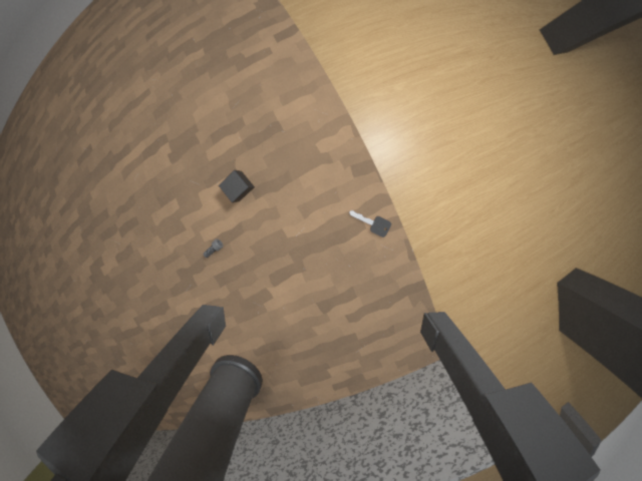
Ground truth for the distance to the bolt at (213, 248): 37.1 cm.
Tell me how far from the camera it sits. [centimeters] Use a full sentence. Along the camera's viewing axis, the bolt at (213, 248) is 37.1 cm out.
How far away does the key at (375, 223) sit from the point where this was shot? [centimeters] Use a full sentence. In camera coordinates, the key at (375, 223) has a depth of 36.1 cm.
